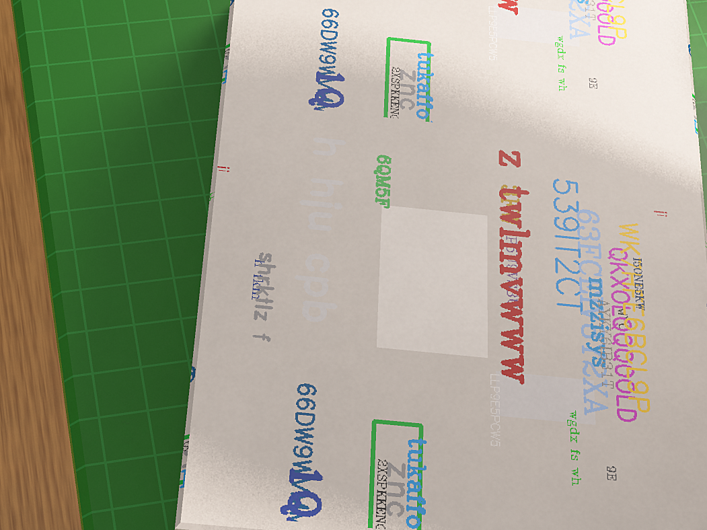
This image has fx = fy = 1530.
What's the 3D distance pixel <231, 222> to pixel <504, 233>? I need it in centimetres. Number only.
4.9
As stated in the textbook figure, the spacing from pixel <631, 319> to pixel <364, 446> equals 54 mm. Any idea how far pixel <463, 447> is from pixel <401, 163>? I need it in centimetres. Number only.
5.6
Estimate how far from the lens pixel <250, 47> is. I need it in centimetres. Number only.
28.7
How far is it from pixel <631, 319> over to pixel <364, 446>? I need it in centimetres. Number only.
5.4
